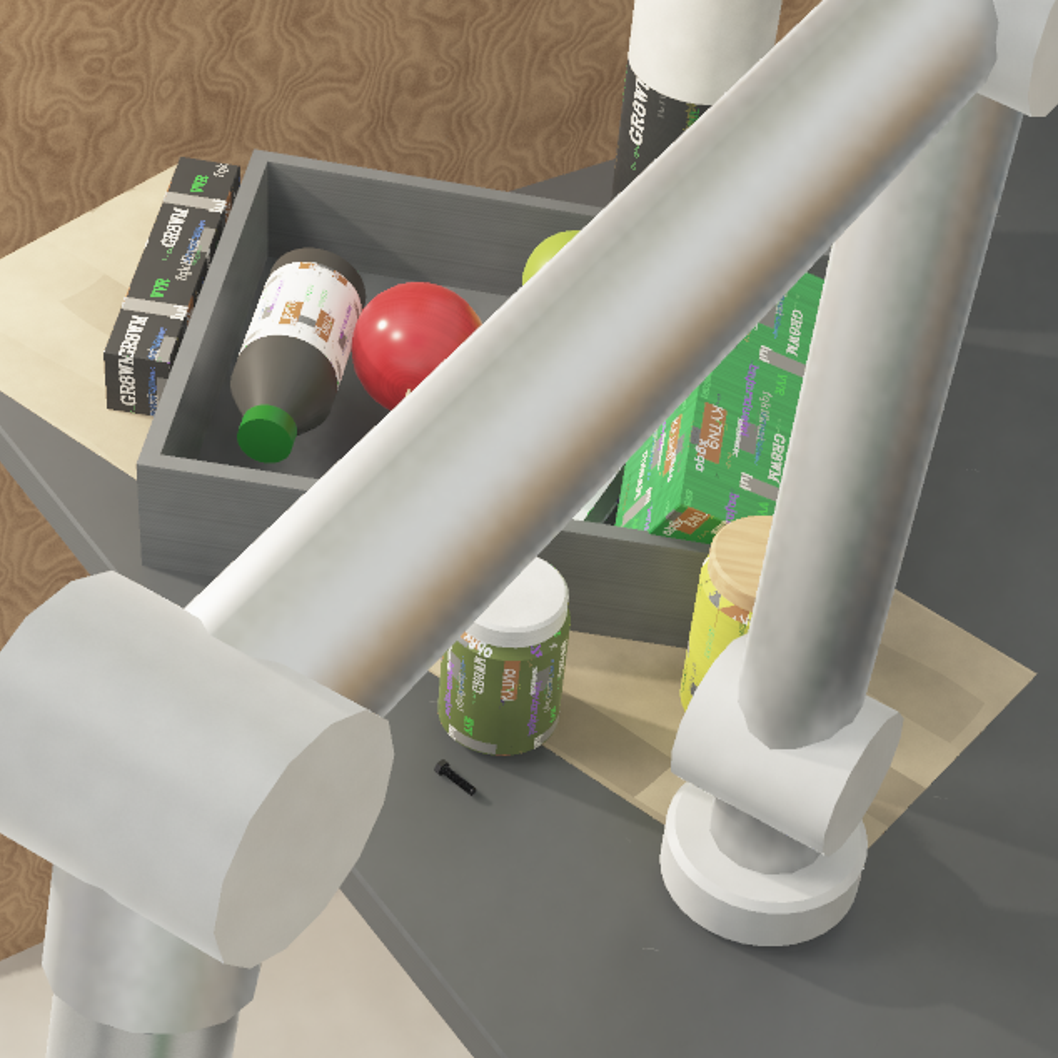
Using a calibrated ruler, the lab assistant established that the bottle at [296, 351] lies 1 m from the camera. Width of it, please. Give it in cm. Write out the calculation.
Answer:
Distance ≈ 100.0 cm (given)
Endpoints: (245, 340), (343, 372)
Span in pixels = √((343 - 245)² + (372 - 340)²) = 103 px
Focal length ≈ 2420 px
Physical span = distance · span in pixels / focal length = 100.0 · 103 / 2420 = 4.3 cm
